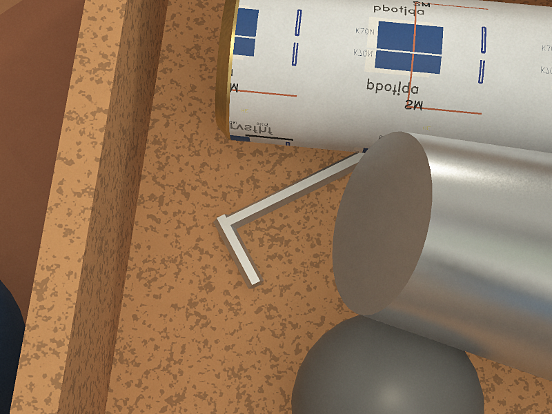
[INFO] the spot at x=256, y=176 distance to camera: 14.5 in.
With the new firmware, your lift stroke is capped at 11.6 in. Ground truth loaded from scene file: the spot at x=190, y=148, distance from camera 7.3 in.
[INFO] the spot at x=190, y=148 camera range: 7.3 in.
